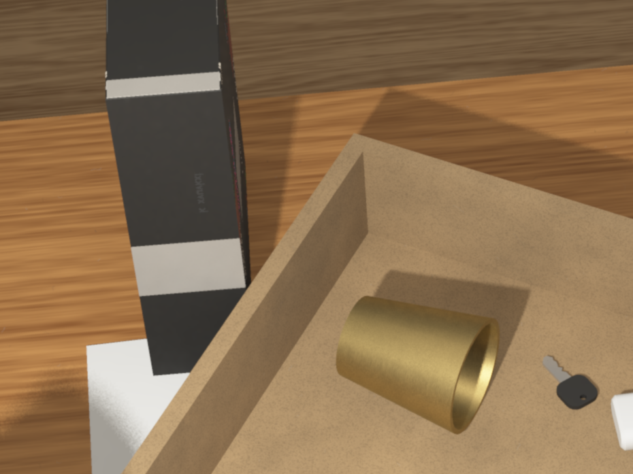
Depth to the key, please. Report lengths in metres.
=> 1.4 m
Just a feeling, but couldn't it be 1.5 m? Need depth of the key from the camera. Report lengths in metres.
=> 1.4 m
